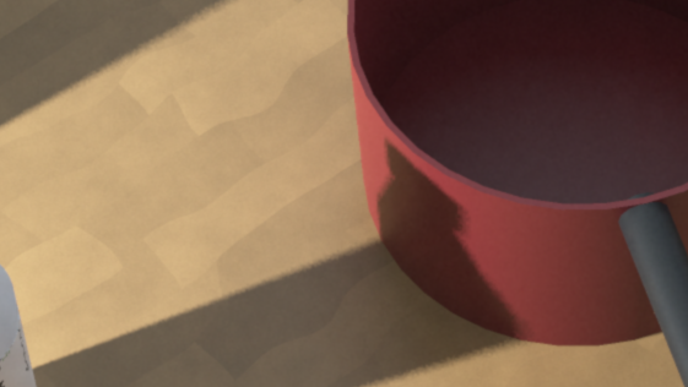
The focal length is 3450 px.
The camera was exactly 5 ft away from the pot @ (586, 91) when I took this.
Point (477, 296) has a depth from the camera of 5 ft.
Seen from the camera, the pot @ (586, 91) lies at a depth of 5 ft.
